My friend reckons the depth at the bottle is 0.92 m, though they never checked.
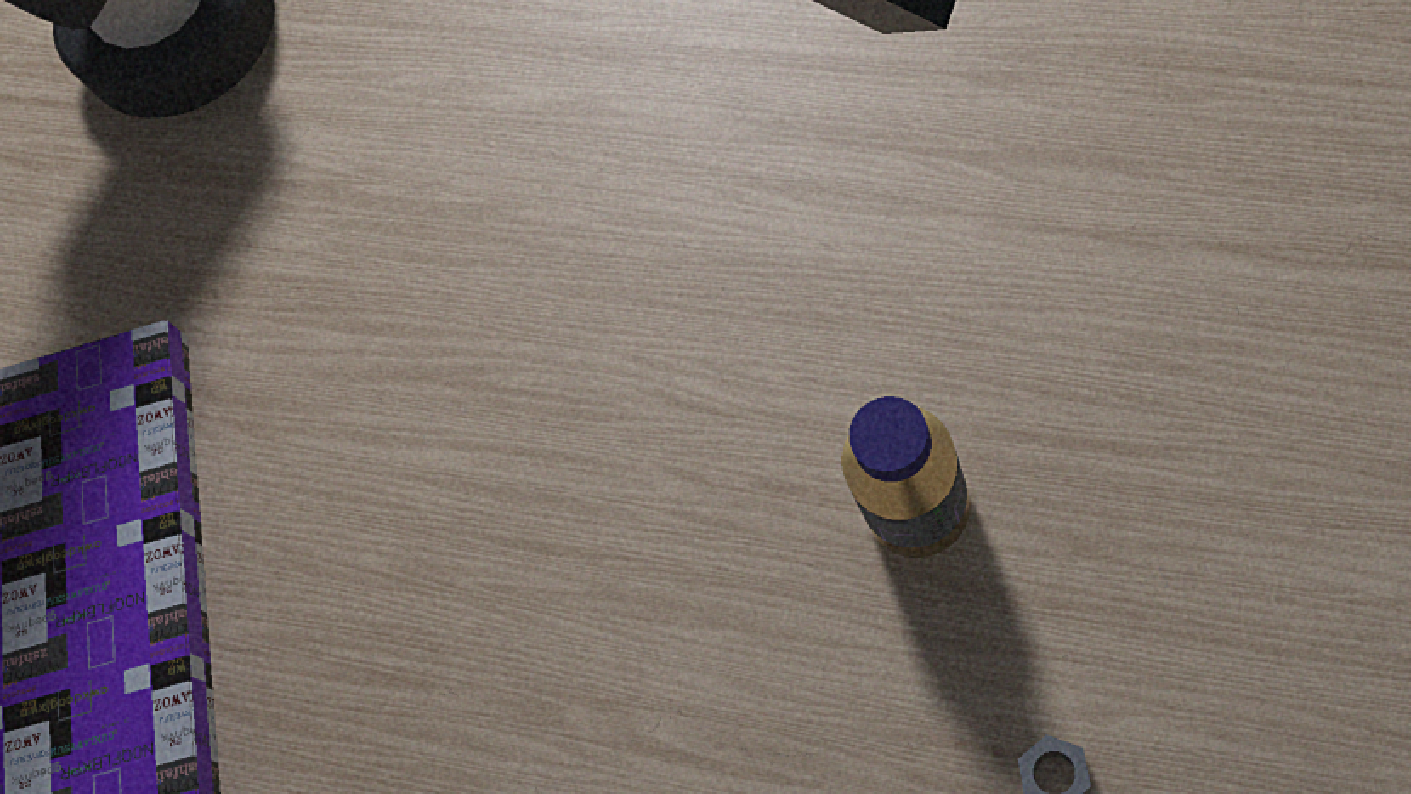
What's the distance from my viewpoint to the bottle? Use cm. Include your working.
Real span ≈ 4.3 cm
Edges: (856, 501), (955, 451)
Span in pixels = √((955 − 856)² + (501 − 451)²) = 111 px
Focal length ≈ 1700 px
Depth = focal length × real span ÷ span in pixels = 1700 × 4.3 ÷ 111 = 65.9 cm
